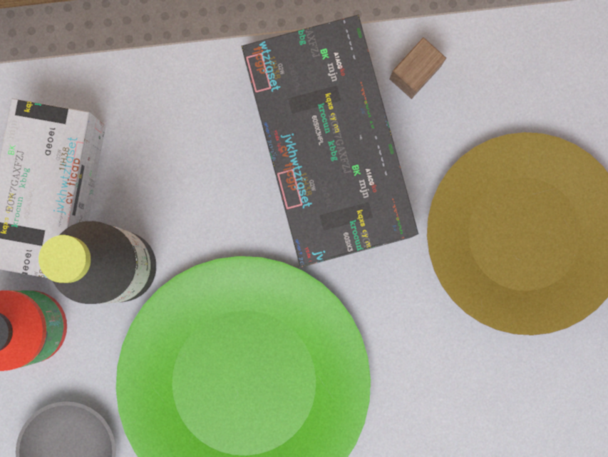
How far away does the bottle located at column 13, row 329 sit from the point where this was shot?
About 81.8 cm

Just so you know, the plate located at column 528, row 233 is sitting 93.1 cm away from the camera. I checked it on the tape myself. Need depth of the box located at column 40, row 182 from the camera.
About 86.1 cm

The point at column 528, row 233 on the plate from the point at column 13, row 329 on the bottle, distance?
About 42.4 cm

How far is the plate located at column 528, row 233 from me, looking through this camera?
93.1 cm

